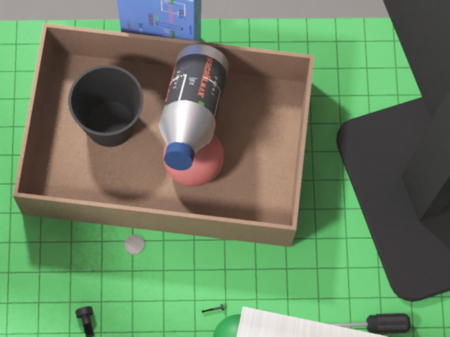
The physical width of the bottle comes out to 0.06 meters.
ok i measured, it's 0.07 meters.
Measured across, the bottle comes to 0.07 meters.
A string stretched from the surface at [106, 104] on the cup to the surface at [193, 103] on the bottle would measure 0.19 meters.
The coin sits 1.68 meters from the camera.
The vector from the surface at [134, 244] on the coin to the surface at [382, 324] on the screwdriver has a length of 0.35 meters.
